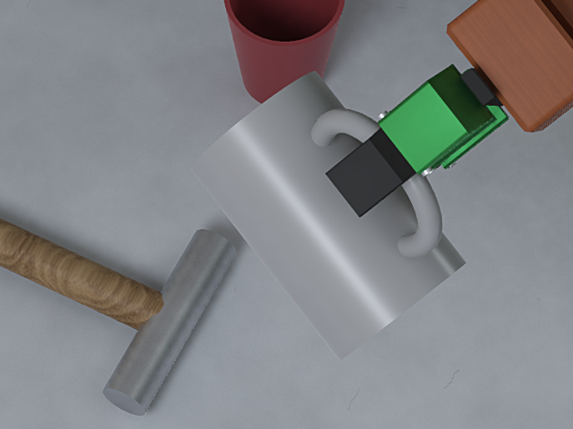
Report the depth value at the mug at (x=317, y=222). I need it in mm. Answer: 872 mm
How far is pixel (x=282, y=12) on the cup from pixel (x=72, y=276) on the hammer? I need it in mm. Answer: 209 mm
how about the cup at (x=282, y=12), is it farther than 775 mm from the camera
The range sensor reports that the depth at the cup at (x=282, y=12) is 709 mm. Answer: No
